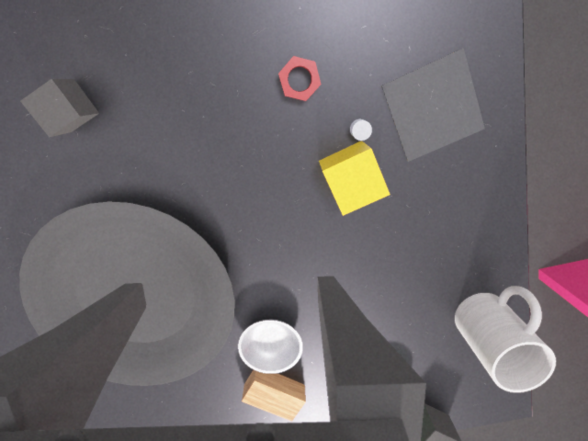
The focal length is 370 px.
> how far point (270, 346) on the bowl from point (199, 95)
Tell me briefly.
Straight line: 33.4 centimeters.
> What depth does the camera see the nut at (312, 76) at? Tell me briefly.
Around 37.9 centimeters.
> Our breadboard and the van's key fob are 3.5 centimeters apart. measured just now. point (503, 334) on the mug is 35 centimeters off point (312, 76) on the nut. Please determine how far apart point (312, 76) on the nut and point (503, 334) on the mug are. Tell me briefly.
35 centimeters
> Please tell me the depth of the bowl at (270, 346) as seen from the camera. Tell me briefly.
51.3 centimeters.
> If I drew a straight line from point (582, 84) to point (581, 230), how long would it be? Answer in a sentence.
It comes to 54.1 centimeters.
